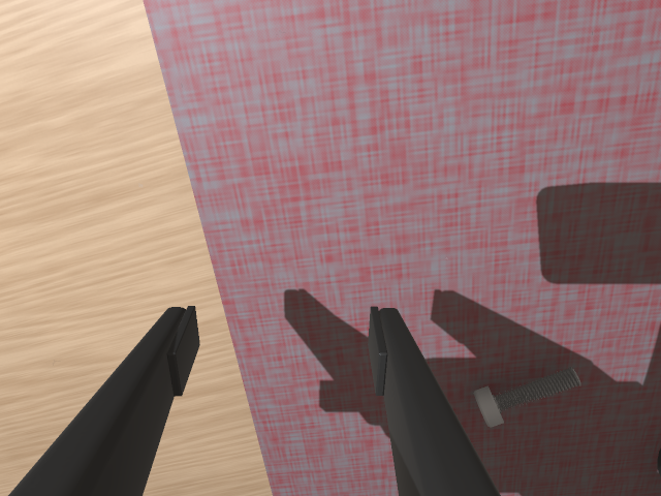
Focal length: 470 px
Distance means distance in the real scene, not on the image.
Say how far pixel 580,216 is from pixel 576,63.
6.5 centimetres
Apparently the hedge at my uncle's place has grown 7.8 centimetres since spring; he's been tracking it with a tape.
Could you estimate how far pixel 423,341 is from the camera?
23.7 centimetres
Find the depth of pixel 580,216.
20.7 centimetres
